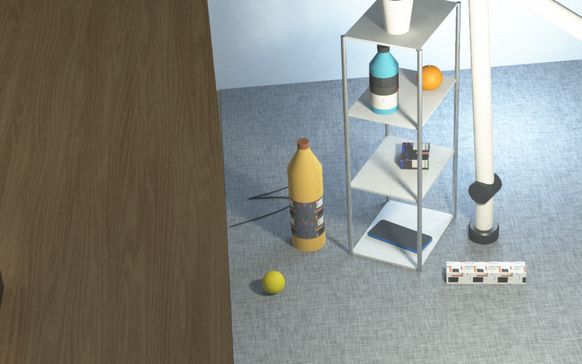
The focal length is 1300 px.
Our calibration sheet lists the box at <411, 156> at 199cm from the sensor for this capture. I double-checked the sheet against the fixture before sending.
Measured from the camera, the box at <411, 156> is 199cm away.
